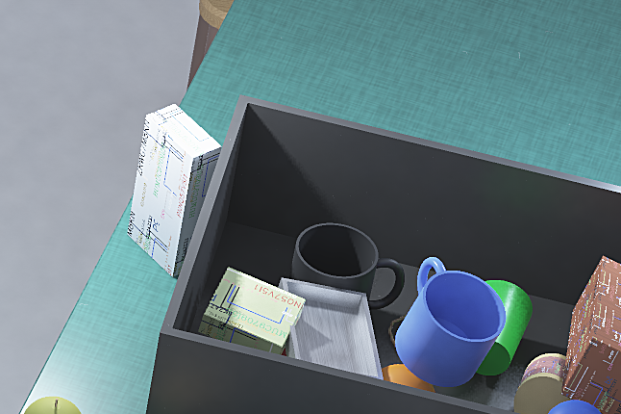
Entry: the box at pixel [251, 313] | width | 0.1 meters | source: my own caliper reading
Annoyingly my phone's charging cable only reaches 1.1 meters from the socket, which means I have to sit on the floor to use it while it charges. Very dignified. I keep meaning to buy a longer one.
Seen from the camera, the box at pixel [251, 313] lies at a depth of 4.87 meters.
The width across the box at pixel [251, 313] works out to 0.1 meters.
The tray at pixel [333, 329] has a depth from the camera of 4.92 meters.
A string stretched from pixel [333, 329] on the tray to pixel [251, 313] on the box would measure 0.12 meters.
